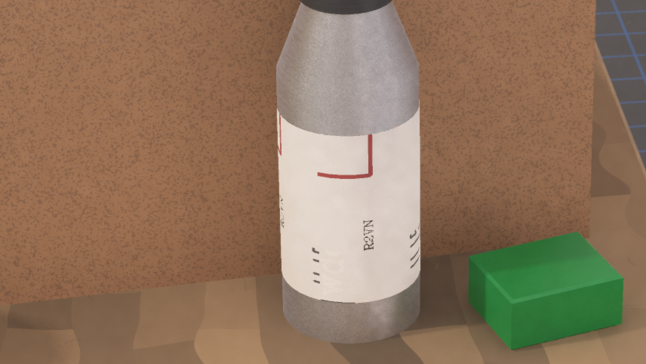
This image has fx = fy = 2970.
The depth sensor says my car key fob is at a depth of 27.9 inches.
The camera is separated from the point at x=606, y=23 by 130.6 inches.
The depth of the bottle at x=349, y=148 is 35.9 inches.
